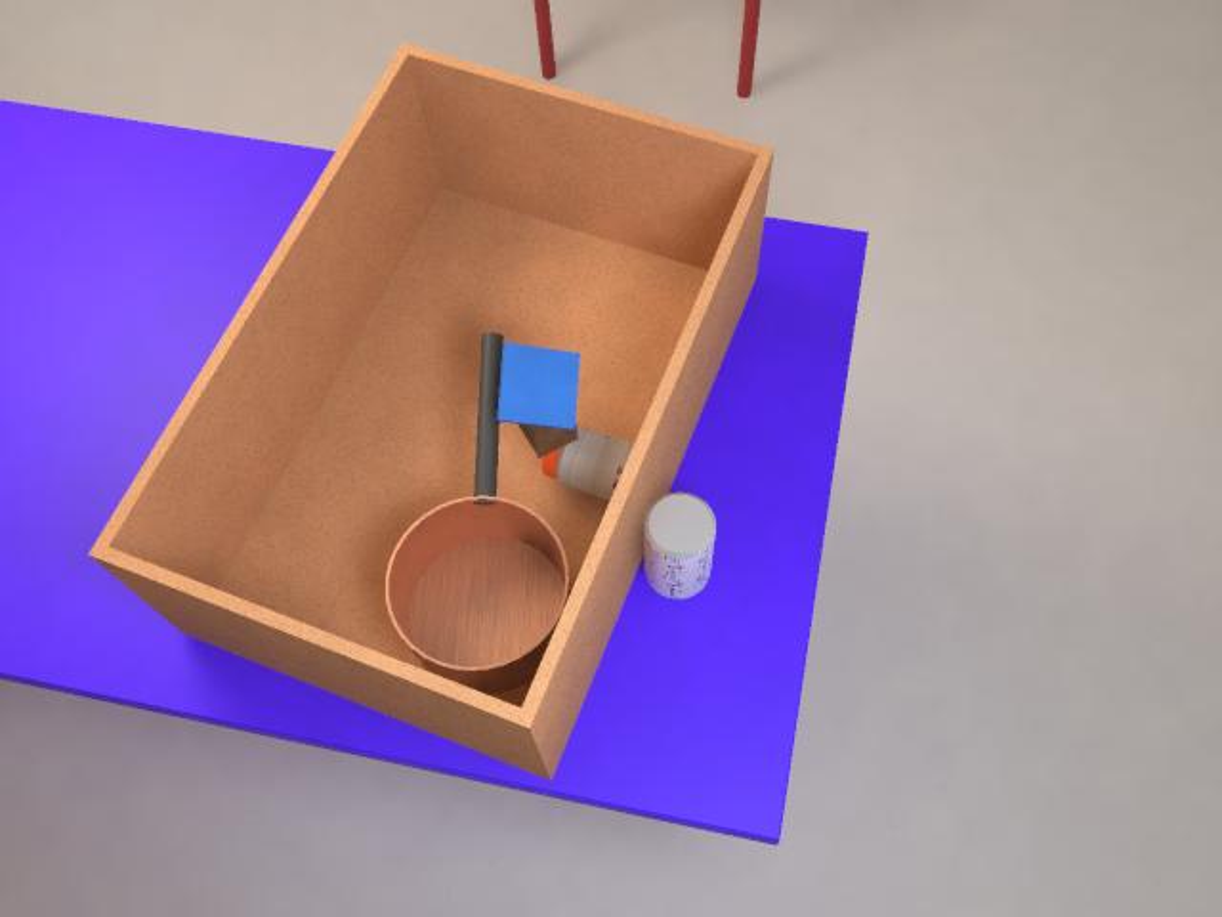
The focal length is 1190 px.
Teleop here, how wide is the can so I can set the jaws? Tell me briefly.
61mm, roughly.
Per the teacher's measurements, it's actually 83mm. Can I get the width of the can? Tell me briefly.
83mm wide.
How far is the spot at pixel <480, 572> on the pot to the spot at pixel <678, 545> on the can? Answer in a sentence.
I get 313mm.
